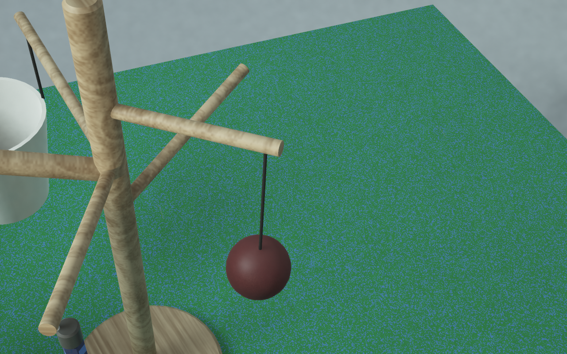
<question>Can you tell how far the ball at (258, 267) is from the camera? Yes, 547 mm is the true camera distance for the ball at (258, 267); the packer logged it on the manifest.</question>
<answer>547 mm.</answer>
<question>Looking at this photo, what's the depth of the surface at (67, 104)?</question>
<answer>About 572 mm.</answer>
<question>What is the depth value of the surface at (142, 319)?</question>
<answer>About 694 mm.</answer>
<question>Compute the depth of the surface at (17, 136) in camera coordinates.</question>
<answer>About 740 mm.</answer>
